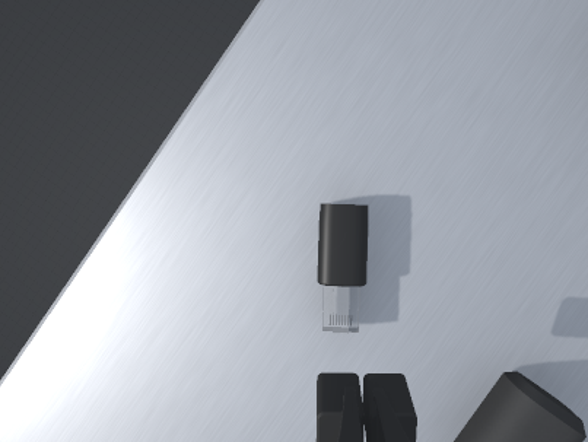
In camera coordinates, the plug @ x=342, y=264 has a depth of 159 millimetres.
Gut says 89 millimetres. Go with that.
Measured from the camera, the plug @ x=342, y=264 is 159 millimetres away.
